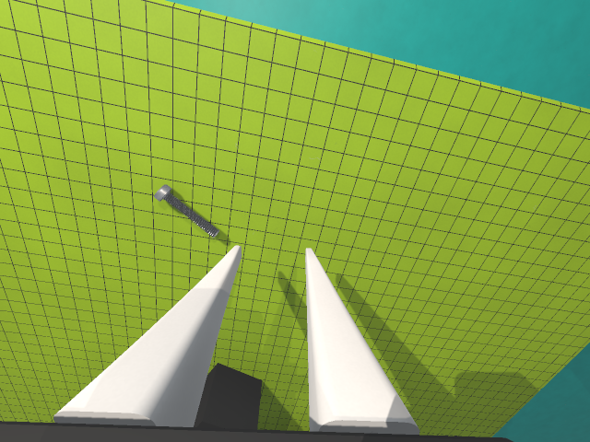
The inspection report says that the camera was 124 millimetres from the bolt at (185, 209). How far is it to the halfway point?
62 millimetres
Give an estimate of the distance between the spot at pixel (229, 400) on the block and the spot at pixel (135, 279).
About 96 millimetres
